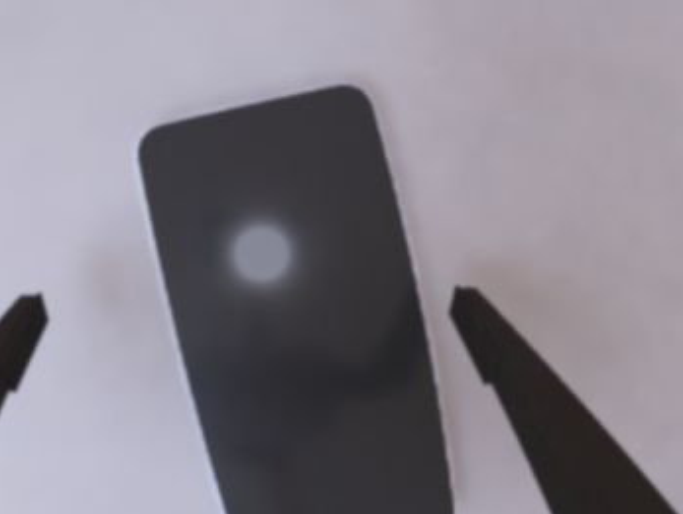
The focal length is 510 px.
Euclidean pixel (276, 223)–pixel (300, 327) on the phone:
3 cm
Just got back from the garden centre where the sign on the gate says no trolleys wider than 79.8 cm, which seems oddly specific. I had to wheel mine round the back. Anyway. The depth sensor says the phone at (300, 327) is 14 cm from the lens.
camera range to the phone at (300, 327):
14 cm
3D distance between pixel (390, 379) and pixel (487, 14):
12.1 cm
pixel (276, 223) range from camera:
13.8 cm
